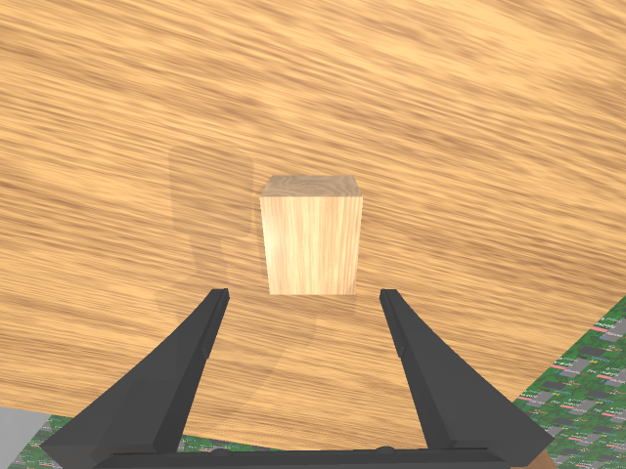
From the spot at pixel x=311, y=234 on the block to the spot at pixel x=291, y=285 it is 3.5 centimetres.
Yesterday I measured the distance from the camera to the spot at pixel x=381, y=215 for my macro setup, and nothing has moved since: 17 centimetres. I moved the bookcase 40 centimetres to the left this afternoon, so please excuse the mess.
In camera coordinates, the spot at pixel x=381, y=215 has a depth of 17 centimetres.
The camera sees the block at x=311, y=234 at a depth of 13.4 centimetres.
